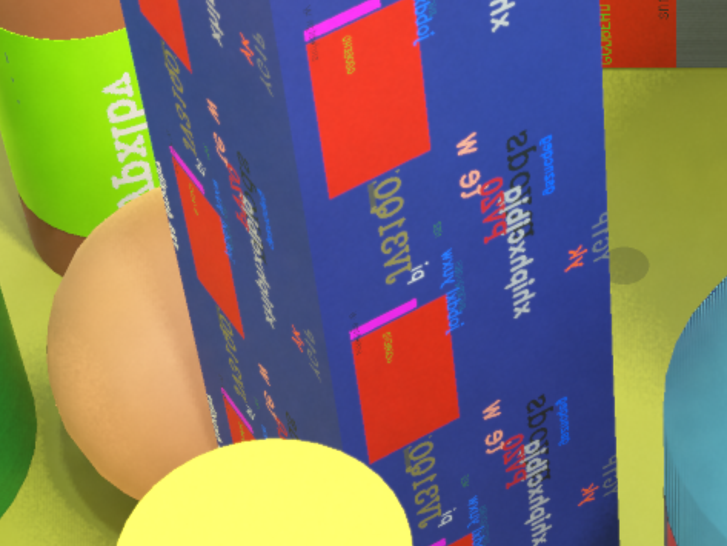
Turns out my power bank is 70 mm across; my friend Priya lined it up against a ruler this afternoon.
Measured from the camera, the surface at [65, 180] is 468 mm away.
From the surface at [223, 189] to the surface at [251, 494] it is 72 mm.
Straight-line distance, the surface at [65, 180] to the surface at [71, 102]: 21 mm.
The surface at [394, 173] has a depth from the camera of 309 mm.
